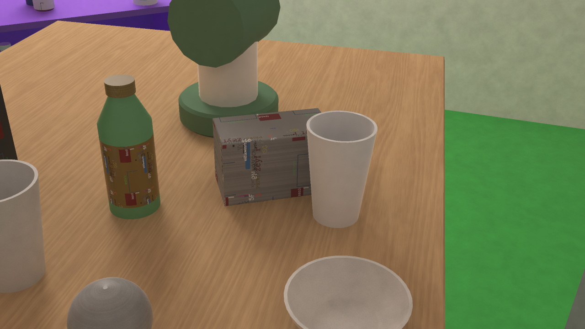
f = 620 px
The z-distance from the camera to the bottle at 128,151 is 24.8 inches.
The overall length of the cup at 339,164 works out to 4.9 inches.
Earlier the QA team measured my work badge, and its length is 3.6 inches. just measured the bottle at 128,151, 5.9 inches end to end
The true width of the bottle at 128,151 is 2.1 inches.
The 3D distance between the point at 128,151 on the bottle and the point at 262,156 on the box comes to 5.4 inches.
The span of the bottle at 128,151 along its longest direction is 5.9 inches.
